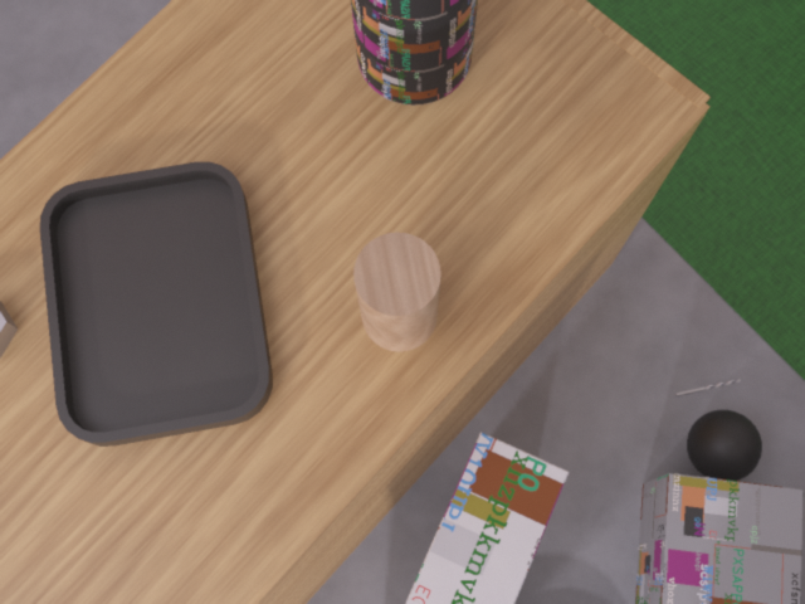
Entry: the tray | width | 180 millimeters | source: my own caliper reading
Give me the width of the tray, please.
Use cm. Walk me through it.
Real span = 18.0 cm (given)
Answer: 18.0 cm
